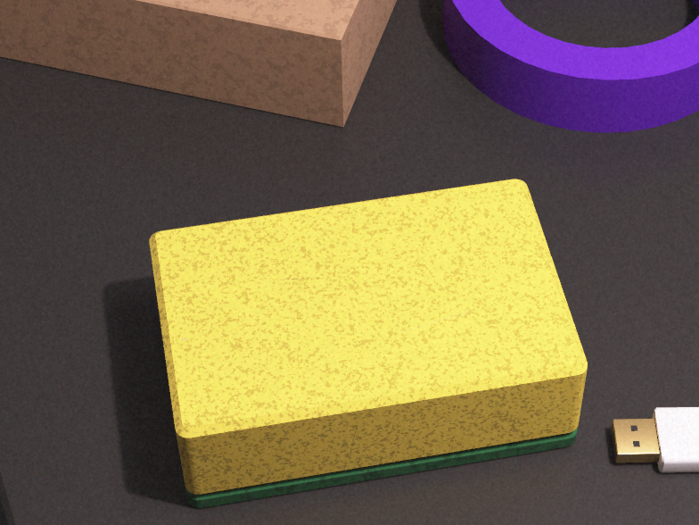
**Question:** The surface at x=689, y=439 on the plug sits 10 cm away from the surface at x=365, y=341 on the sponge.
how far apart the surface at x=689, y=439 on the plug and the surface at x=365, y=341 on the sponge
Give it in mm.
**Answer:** 100

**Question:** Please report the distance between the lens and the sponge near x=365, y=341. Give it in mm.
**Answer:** 465

